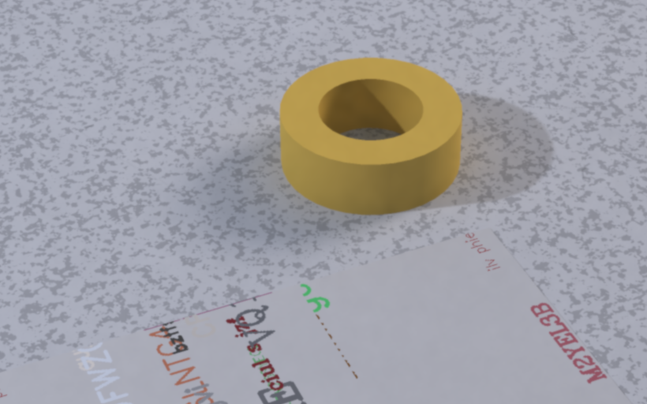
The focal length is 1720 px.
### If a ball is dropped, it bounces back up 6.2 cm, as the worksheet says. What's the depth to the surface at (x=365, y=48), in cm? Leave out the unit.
58.2

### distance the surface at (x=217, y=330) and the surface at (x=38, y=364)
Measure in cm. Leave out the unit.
5

